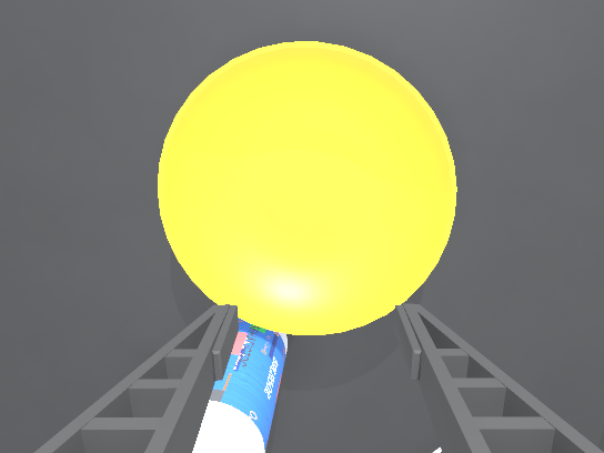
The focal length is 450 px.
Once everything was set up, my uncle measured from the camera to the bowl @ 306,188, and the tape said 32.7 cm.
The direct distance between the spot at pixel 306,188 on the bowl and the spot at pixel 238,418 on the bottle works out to 16.1 cm.
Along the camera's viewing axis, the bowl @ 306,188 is 32.7 cm out.
